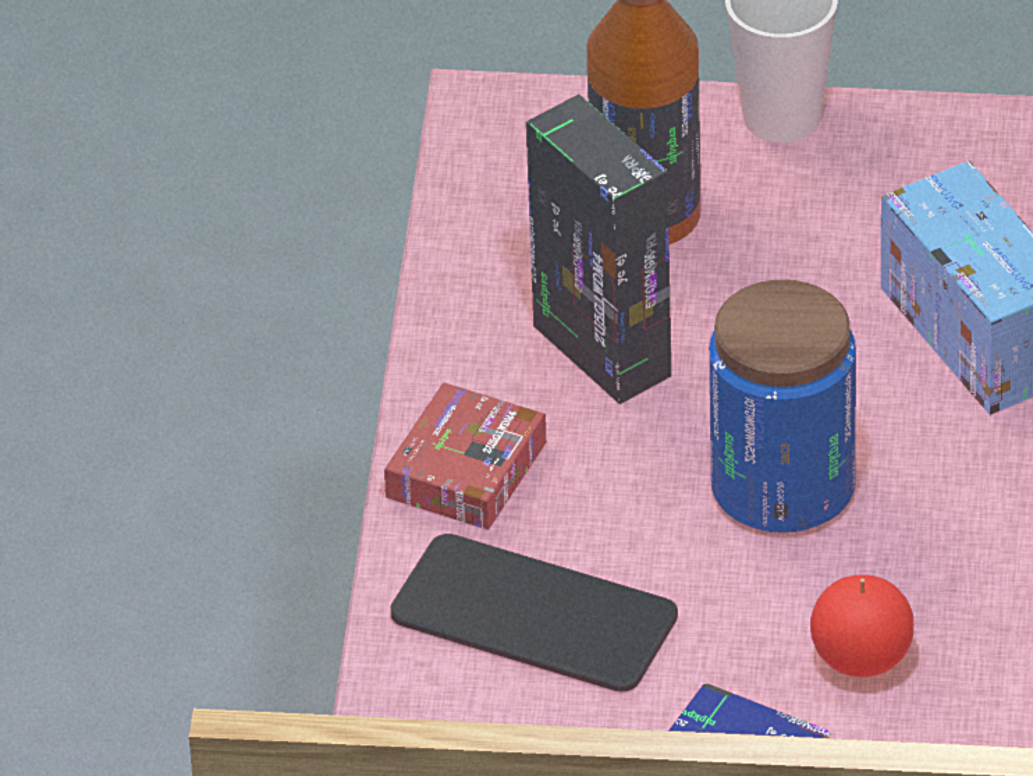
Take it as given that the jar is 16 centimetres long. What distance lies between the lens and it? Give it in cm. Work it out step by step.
Actual size ≈ 16.0 cm (given)
Edges: (782, 279), (782, 531)
Size in the image = 531 − 279 = 252 px
Focal length ≈ 7580 px
Distance from the camera = focal length × actual size / size in the image = 7580 × 16.0 / 252 = 481.3 cm
